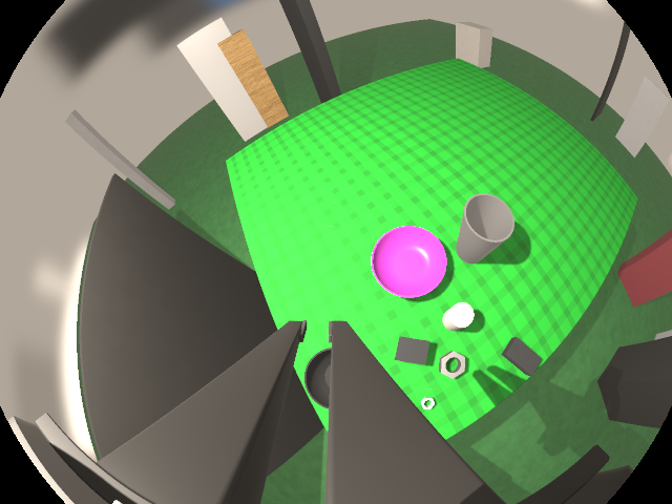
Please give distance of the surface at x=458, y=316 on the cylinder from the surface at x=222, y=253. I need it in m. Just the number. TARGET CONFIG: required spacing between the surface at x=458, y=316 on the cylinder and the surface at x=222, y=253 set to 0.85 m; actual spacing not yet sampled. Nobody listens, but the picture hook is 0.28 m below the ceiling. 1.035
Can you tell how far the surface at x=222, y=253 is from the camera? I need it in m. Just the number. 1.02
